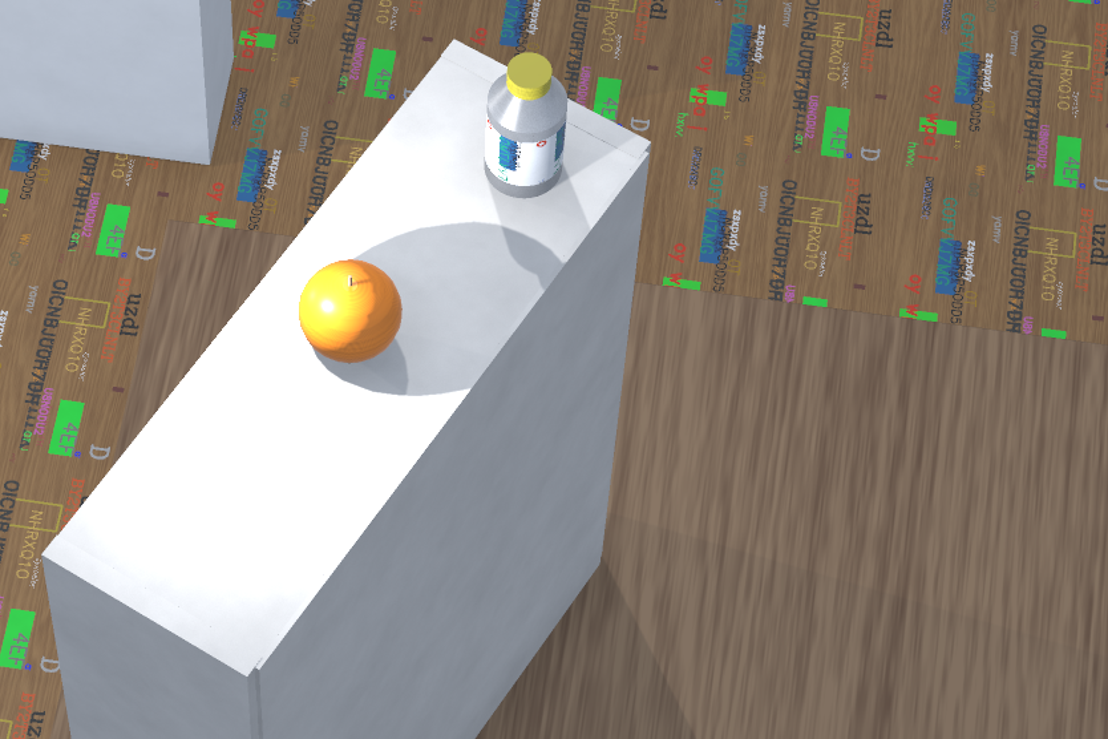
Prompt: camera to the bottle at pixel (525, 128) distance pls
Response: About 2.4m.

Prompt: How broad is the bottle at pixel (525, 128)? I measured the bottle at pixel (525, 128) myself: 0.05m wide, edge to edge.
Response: 0.05m

